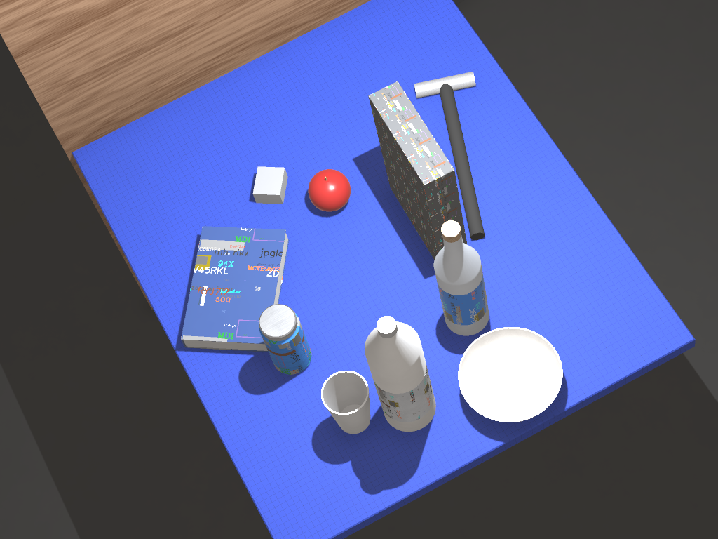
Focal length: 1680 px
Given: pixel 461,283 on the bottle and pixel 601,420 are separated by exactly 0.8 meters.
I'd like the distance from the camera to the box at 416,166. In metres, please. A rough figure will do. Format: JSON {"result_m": 2.5}
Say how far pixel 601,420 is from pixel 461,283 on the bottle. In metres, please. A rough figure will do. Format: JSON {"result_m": 0.8}
